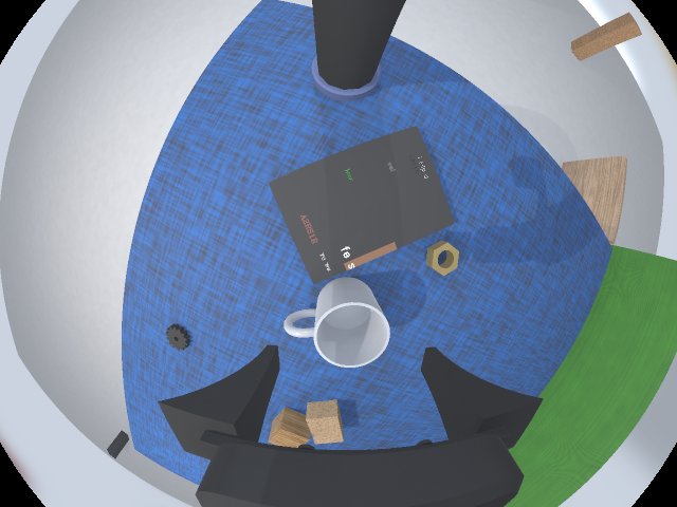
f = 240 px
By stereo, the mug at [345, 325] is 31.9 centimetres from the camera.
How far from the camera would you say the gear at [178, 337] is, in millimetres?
306 millimeters.
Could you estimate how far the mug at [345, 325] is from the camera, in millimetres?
319 millimeters.
